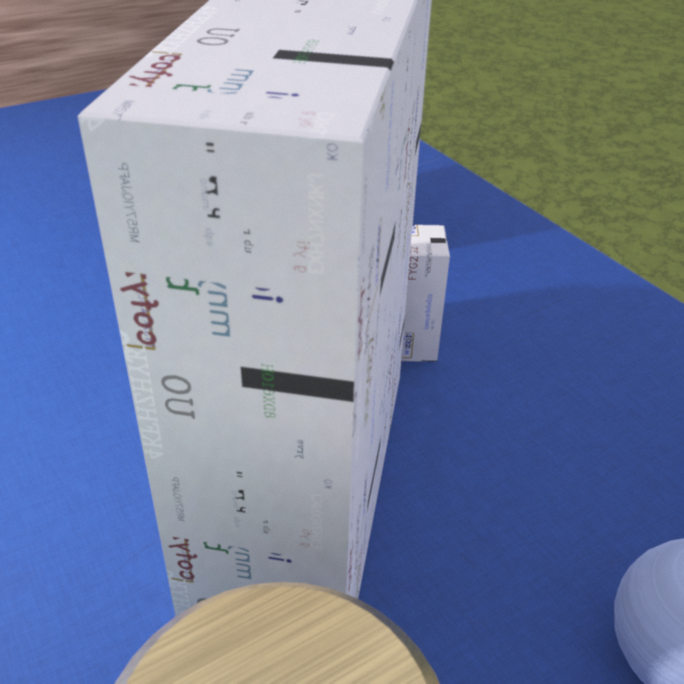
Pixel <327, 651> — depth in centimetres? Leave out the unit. 17.2
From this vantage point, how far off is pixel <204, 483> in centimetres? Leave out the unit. 23
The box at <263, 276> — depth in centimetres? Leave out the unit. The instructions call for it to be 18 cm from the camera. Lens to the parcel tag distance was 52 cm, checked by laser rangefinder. 18.1
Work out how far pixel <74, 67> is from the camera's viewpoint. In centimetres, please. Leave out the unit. 70.3
